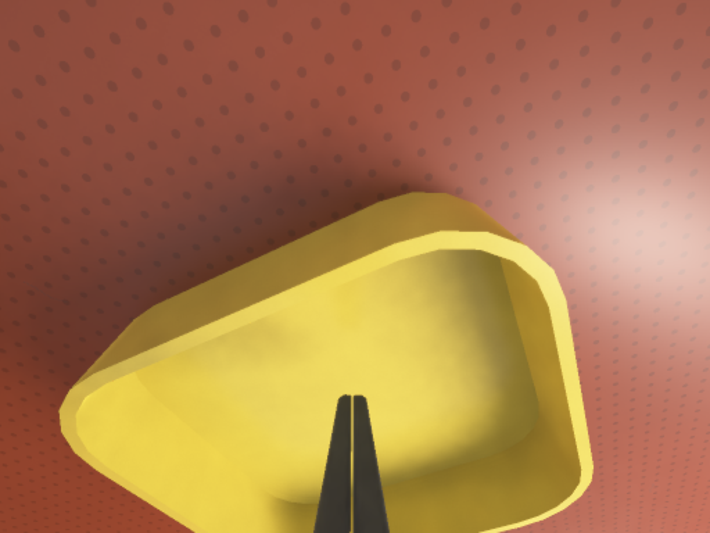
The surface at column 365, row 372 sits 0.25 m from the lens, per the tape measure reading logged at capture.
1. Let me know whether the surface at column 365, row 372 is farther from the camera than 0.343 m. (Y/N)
N.
